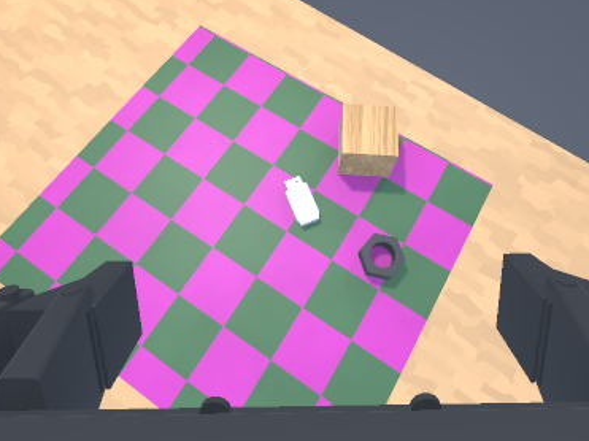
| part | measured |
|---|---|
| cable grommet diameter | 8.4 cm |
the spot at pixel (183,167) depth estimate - 39.4 cm.
